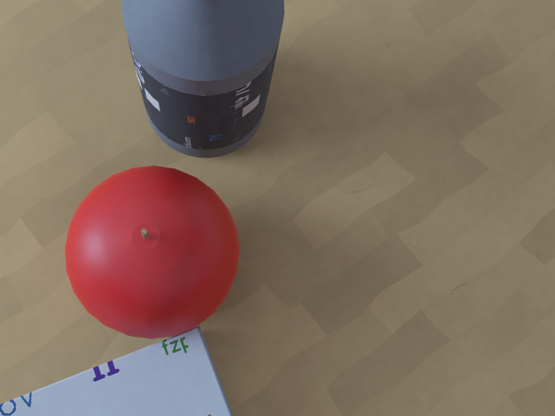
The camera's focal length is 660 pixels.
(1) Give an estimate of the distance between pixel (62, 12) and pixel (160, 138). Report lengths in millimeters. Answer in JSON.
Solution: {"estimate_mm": 98}
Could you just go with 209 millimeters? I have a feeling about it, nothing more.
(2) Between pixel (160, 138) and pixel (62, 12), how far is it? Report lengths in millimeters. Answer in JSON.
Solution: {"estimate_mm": 98}
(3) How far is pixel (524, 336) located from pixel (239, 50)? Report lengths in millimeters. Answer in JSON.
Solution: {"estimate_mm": 224}
